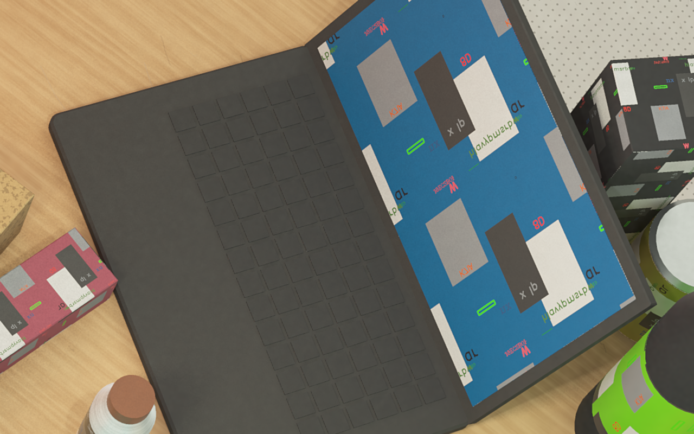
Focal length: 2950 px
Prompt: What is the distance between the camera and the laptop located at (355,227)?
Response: 2.12 m.

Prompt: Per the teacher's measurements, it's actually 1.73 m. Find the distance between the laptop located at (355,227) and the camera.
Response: 1.73 m.

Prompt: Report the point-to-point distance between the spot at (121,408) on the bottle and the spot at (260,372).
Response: 0.13 m.

